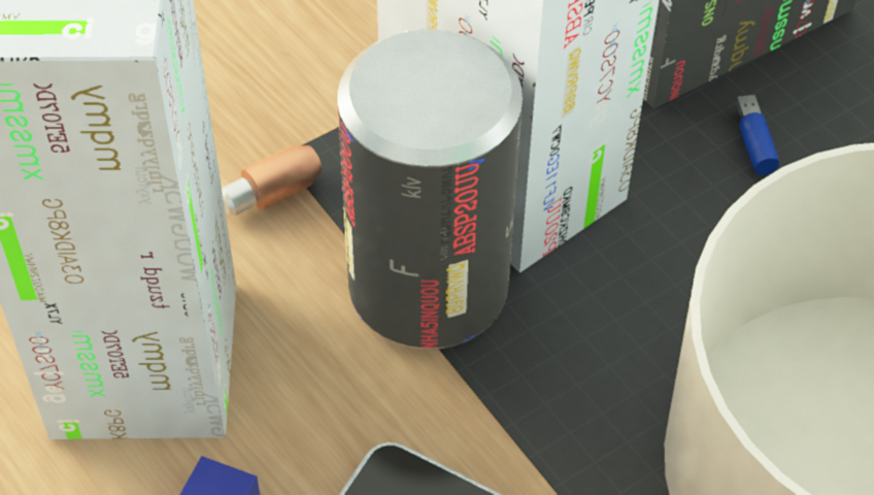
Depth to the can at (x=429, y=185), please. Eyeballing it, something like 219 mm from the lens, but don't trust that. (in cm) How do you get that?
Real size ≈ 6.3 cm
Edges: (343, 189), (514, 189)
Size in pixels = 514 − 343 = 171 px
Focal length ≈ 1620 px
Depth = focal length × real size / size in pixels = 1620 × 6.3 / 171 = 59.7 cm
